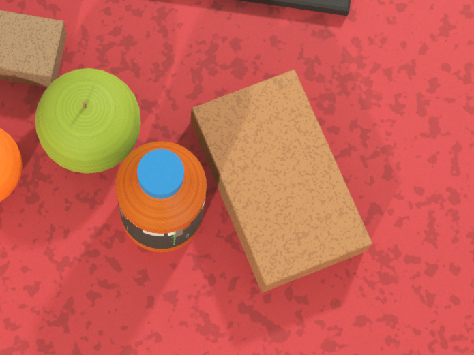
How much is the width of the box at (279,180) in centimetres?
9 cm
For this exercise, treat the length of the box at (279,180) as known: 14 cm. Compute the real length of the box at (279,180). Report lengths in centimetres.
14 cm
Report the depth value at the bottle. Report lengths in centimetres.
74 cm
